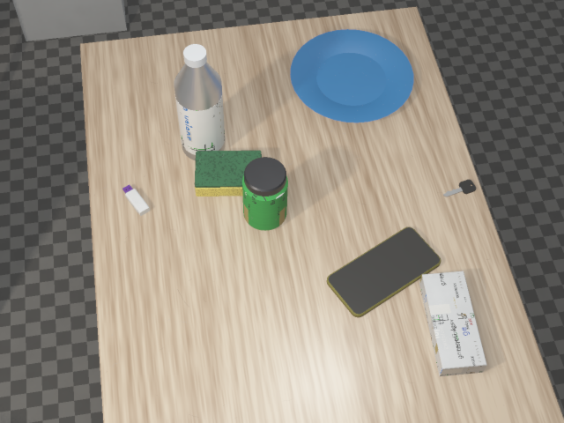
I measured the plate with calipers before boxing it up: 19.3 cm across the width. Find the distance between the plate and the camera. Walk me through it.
Physical size = 19.3 cm, as given
Edges: (290, 75), (412, 75)
Apparent size = 412 − 290 = 122 px
Focal length ≈ 860 px
Distance from the camera = focal length × physical size / apparent size = 860 × 19.3 / 122 = 136.0 cm
